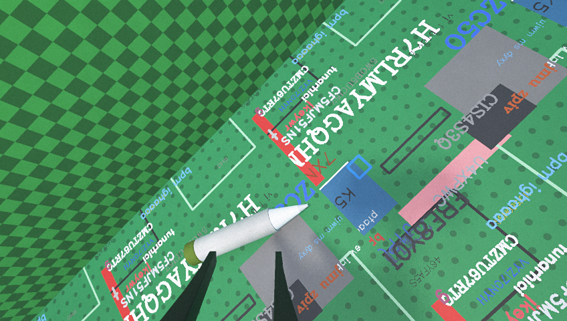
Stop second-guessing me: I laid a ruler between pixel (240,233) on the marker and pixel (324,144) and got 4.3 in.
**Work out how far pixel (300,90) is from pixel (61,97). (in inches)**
14.2

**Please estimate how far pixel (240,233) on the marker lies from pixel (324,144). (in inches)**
4.3

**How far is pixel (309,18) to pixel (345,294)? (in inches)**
22.8

